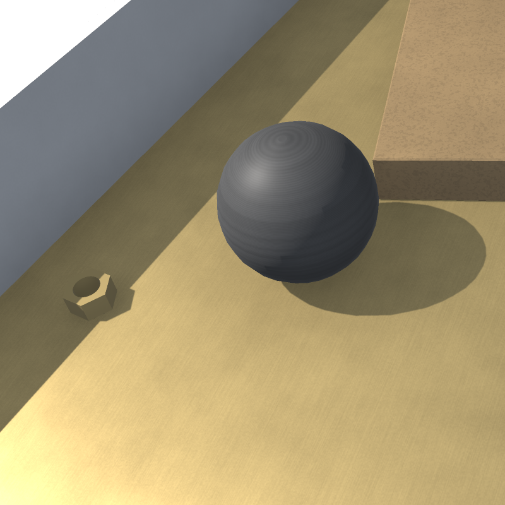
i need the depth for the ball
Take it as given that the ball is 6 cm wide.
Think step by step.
Actual size: about 6.0 cm (your figure)
Opposite edges: (217, 202), (378, 202)
Apparent size = 378 - 217 = 161 px
Focal length: about 890 px
Distance = focal length * actual size / apparent size = 890 * 6.0 / 161 = 33.2 cm
